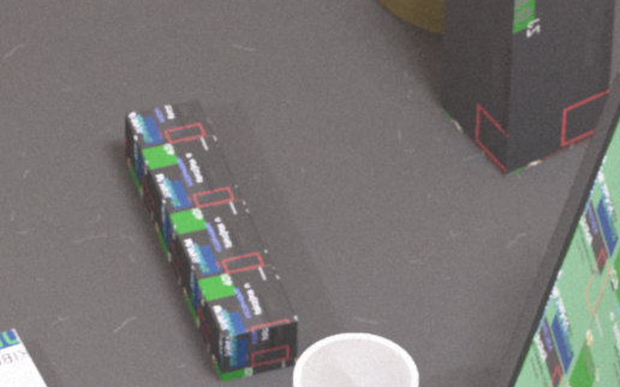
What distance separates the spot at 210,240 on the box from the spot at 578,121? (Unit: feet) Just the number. 0.8
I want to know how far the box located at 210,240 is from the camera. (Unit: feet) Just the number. 11.5
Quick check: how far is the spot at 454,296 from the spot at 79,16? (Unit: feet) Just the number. 1.1
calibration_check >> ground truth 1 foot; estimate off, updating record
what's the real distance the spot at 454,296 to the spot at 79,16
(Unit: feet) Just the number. 1
